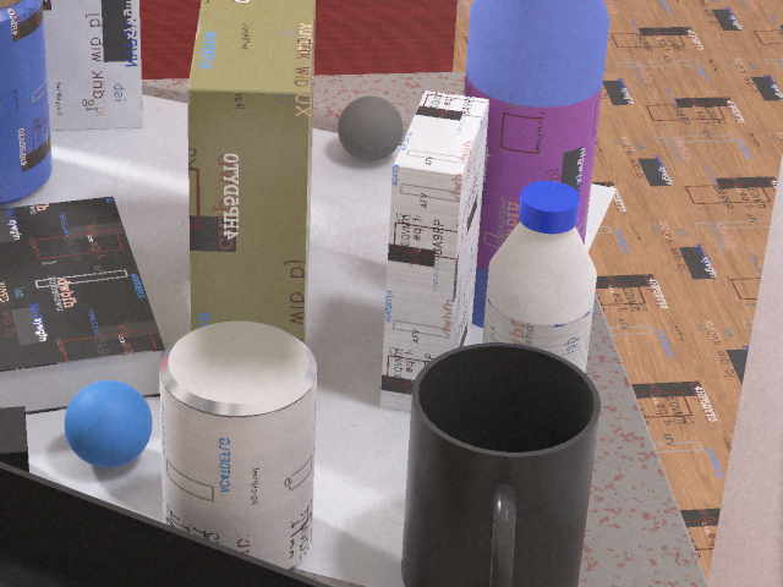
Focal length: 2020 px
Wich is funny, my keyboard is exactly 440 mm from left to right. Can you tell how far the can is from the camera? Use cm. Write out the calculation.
Physical size: about 10.9 cm
Edges: (237, 322), (237, 550)
Size in pixels = 550 - 322 = 228 px
Depth = focal length * physical size / size in pixels = 2020 * 10.9 / 228 = 96.6 cm
